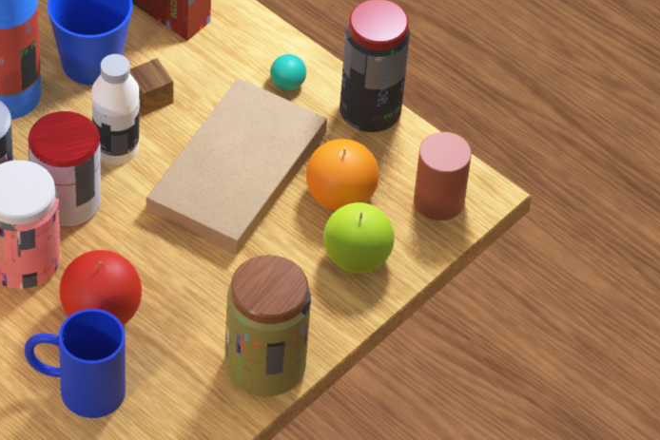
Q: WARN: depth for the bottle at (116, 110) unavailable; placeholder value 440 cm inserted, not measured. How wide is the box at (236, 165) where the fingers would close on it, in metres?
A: 0.12m.
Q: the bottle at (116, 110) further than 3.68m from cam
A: No.
